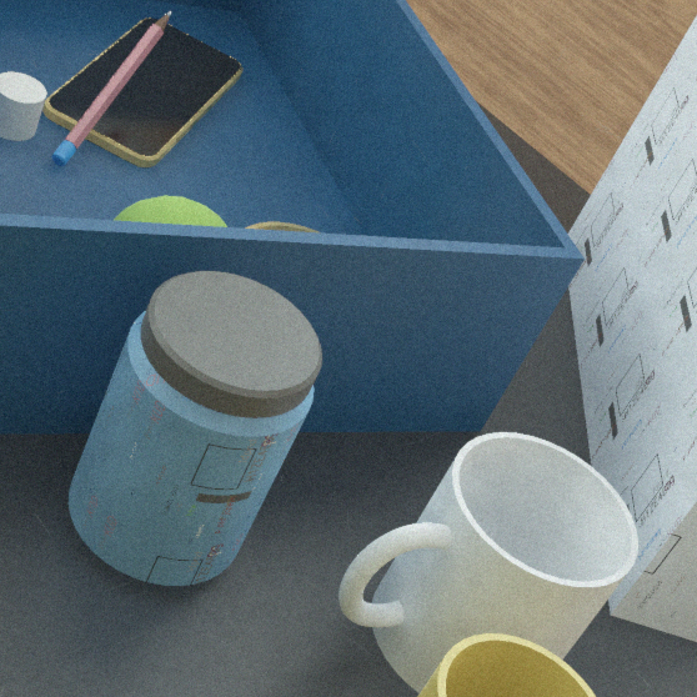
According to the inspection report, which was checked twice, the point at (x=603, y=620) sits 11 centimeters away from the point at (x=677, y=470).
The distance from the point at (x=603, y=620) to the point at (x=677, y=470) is 11 centimeters.
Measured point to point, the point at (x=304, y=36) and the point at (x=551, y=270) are 42.1 centimeters apart.
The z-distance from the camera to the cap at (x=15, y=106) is 112.8 centimeters.
